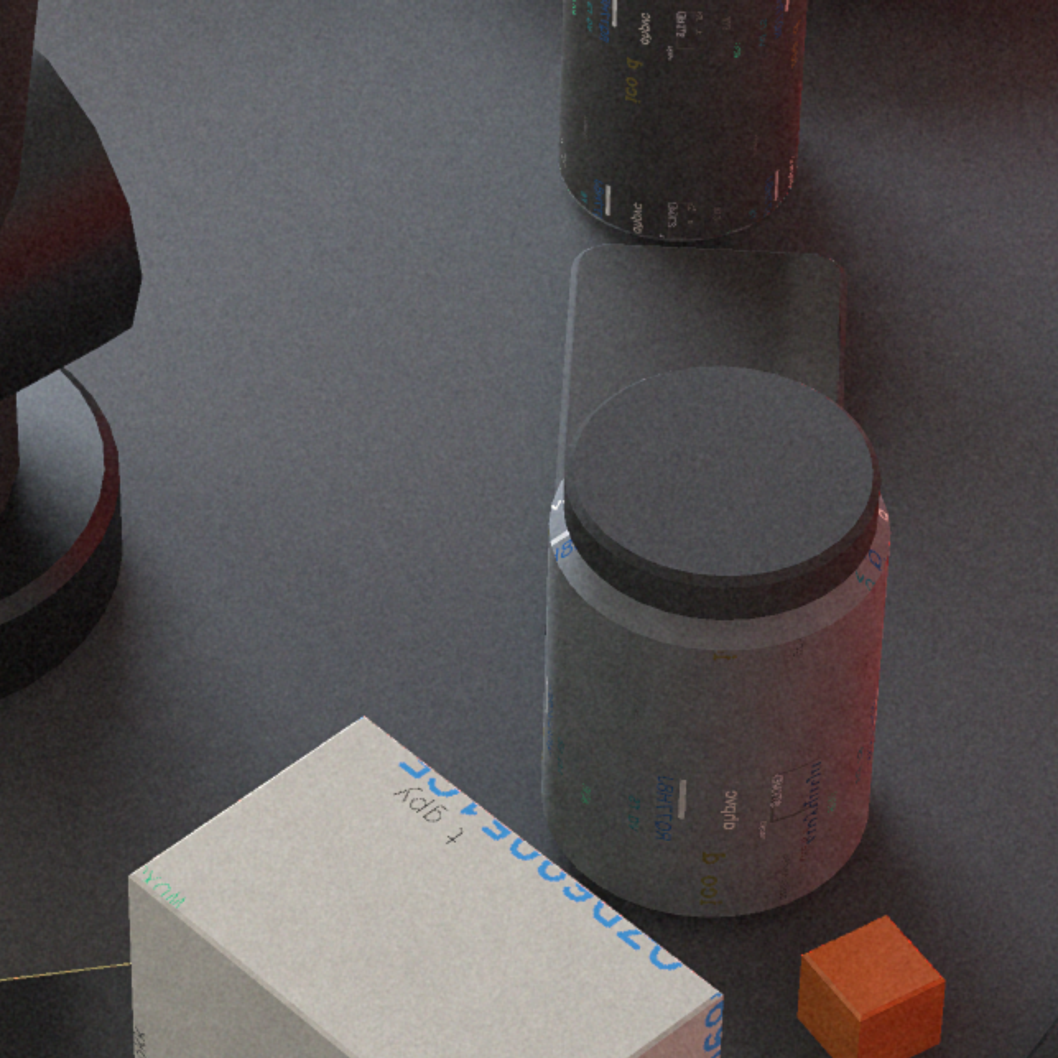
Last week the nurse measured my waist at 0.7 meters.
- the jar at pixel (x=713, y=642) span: 0.14 meters
